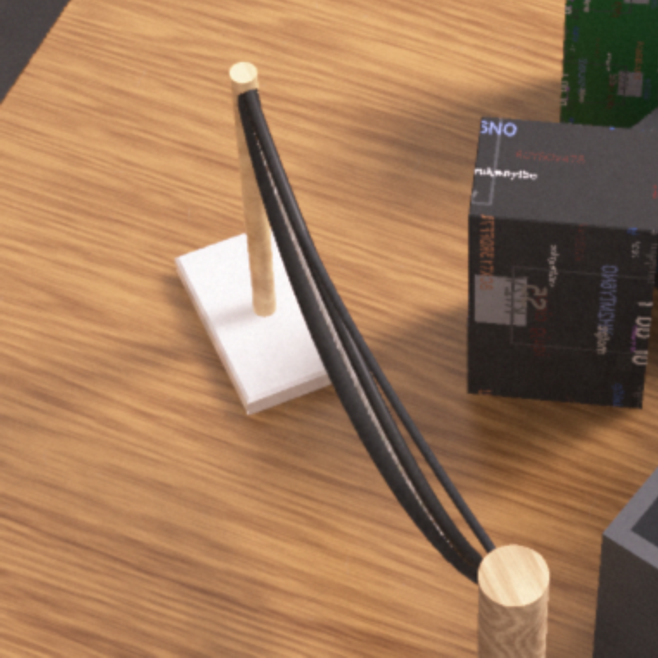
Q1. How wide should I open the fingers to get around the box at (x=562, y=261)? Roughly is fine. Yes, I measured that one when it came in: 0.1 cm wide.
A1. Roughly 0.1 meters. The 0.1 cm figure must have the wrong number or unit.

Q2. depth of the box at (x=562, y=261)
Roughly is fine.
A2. Roughly 1.4 meters.

